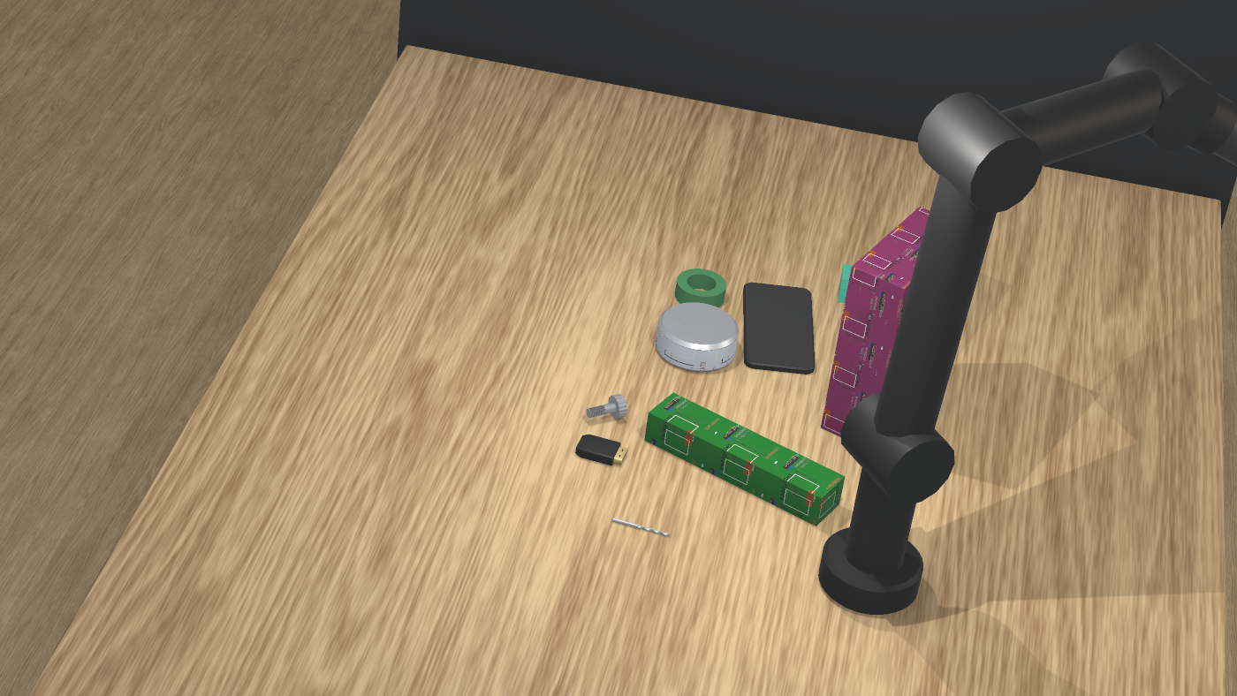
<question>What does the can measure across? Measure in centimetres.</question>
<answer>8 cm</answer>
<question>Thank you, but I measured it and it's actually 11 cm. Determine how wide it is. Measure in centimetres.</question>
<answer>11 cm</answer>
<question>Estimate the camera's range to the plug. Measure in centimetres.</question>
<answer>319 cm</answer>
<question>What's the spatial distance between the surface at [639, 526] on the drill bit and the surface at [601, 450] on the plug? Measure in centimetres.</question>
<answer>15 cm</answer>
